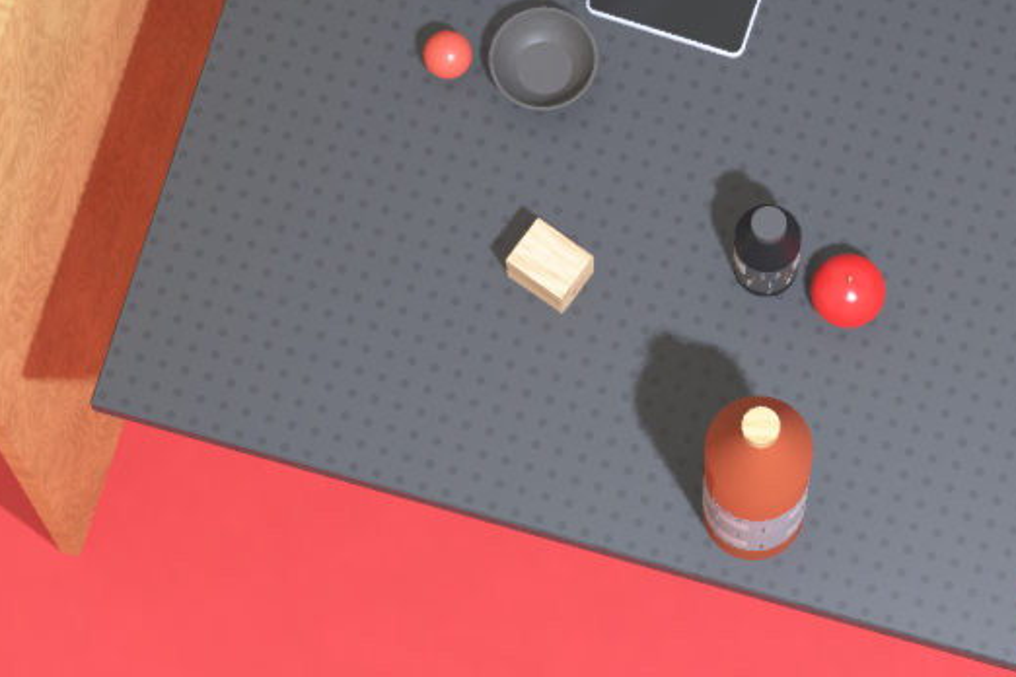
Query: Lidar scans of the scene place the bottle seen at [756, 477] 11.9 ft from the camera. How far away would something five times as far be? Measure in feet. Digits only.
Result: 59.5
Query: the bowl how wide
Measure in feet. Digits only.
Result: 0.3
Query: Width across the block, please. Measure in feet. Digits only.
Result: 0.2
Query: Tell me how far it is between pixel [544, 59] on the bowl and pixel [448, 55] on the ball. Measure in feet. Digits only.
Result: 0.3
